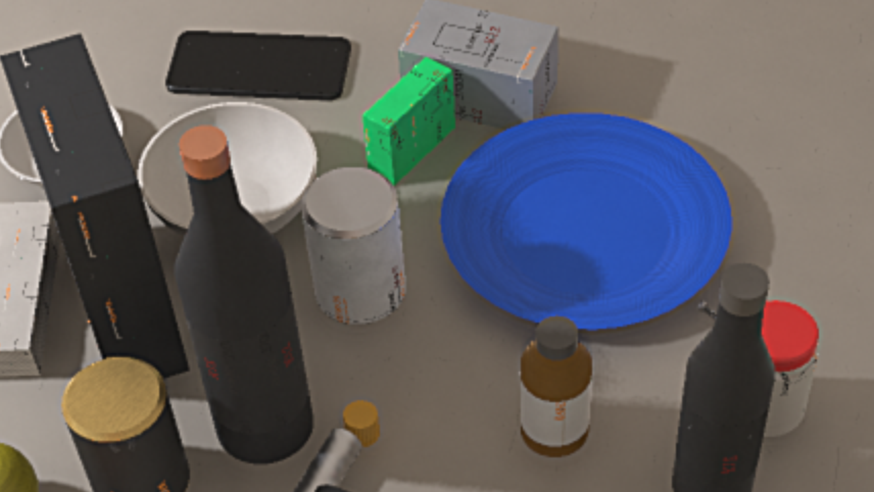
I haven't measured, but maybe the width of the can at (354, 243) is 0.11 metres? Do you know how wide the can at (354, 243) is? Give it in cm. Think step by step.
Depth ≈ 128.9 cm
Edges: (310, 250), (401, 240)
Size in the image = sqrt((401 - 310)^2 + (250 - 240)^2) = 92 px
Focal length ≈ 1690 px
Physical size = depth * size in the image / focal length = 128.9 * 92 / 1690 = 7.0 cm
